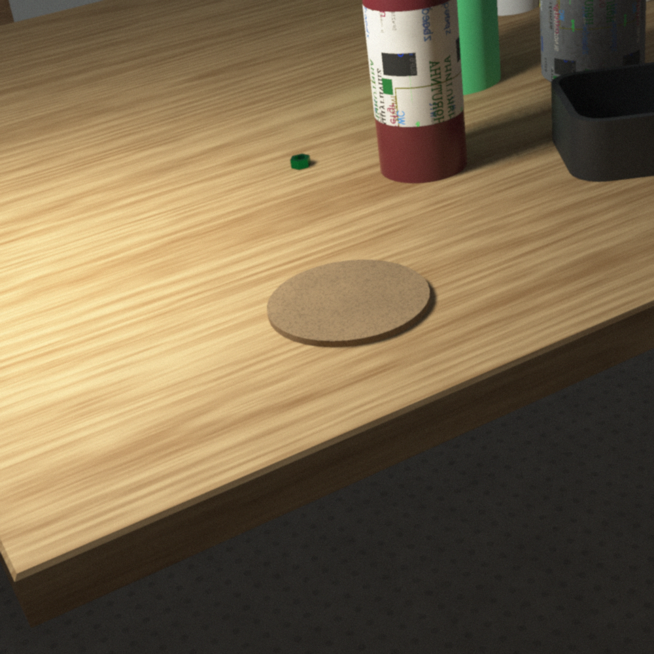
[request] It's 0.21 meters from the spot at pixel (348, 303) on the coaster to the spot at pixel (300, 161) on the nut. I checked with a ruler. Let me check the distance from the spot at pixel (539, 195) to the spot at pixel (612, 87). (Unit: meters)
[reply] 0.126 meters.
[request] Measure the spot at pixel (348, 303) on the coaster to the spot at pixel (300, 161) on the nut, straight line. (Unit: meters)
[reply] 0.21 meters.
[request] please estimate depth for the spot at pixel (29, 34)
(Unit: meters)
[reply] 1.221 meters.
